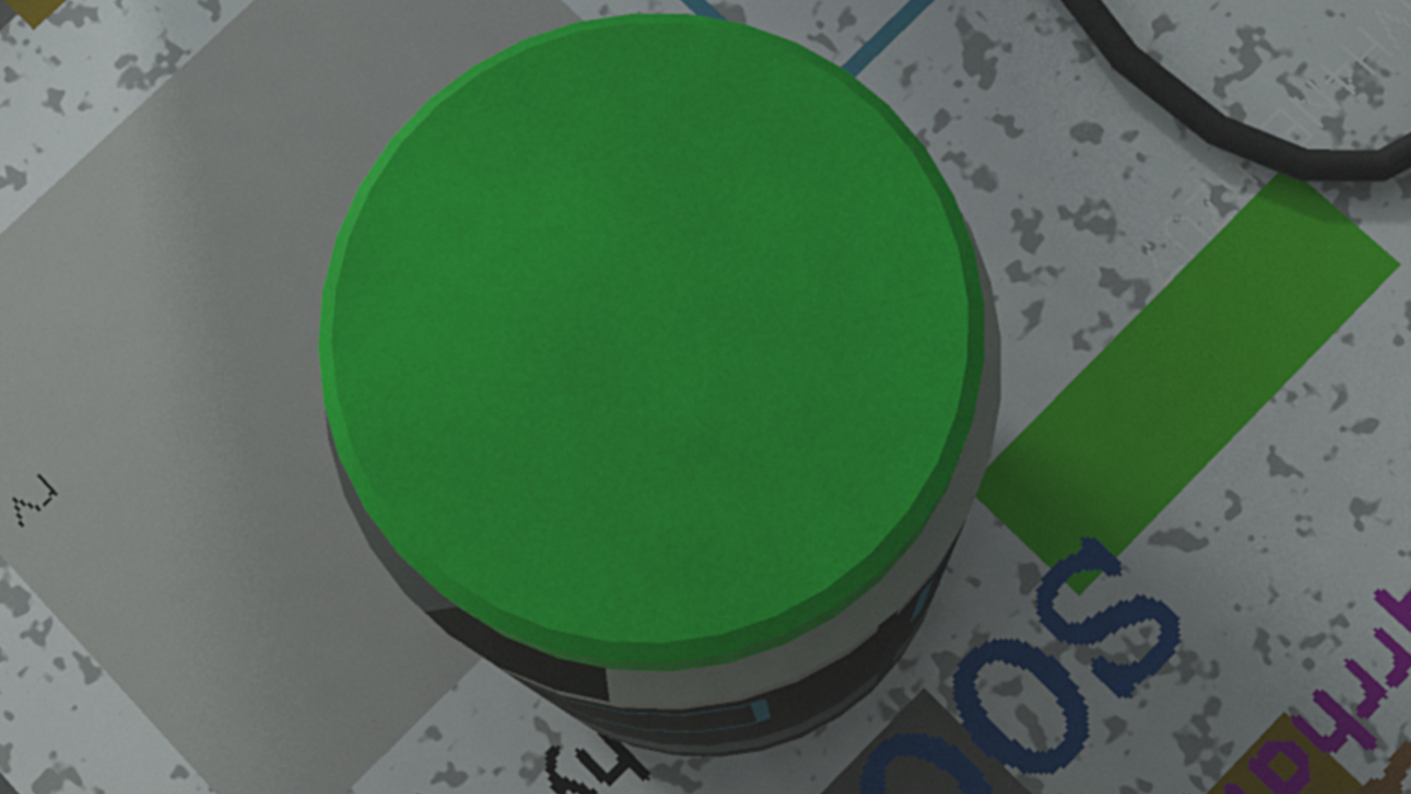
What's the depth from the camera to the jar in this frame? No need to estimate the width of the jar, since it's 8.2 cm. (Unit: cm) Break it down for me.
True size = 8.2 cm (your figure)
Edges: (371, 168), (950, 554)
Apparent size = √((950 − 371)² + (554 − 168)²) = 696 px
Focal length ≈ 2290 px
Distance = focal length × true size ÷ apparent size = 2290 × 8.2 ÷ 696 = 27.0 cm
